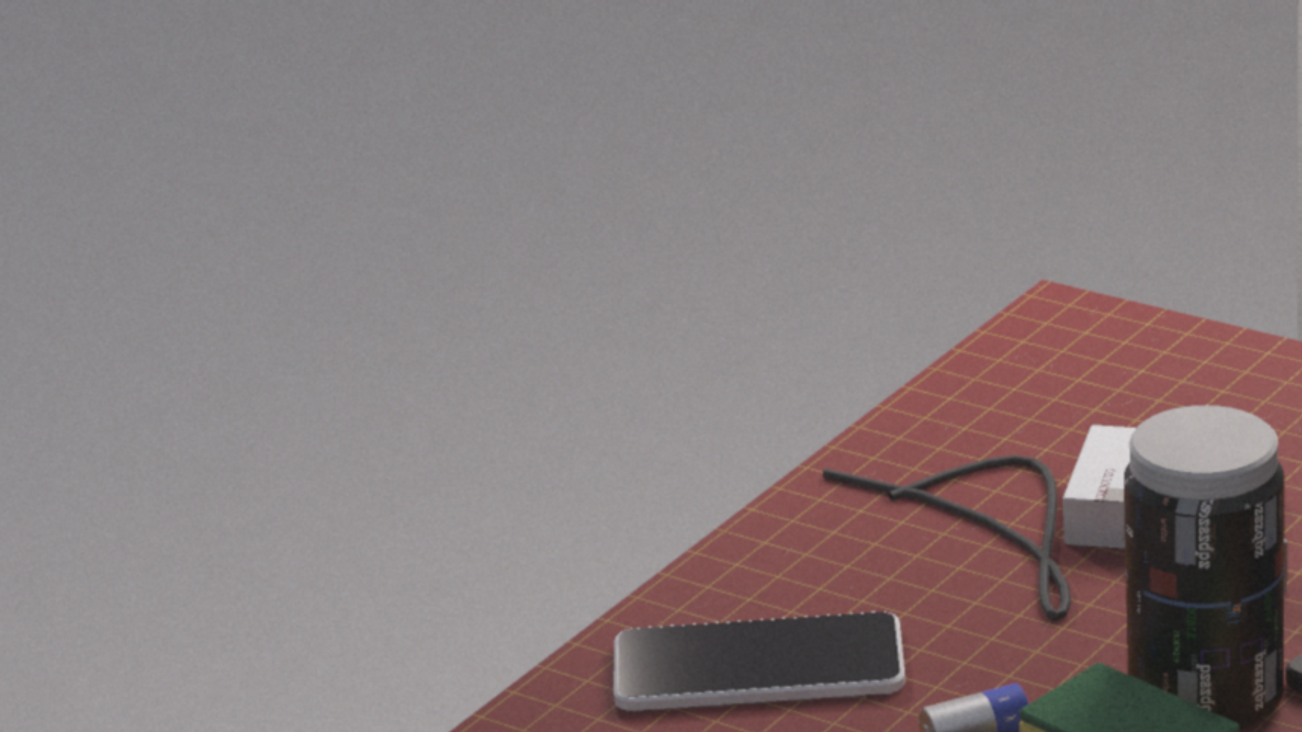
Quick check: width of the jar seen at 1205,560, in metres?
0.08 m.
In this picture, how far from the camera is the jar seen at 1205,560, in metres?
1.92 m.
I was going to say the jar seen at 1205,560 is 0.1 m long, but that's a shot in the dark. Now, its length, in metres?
0.15 m.
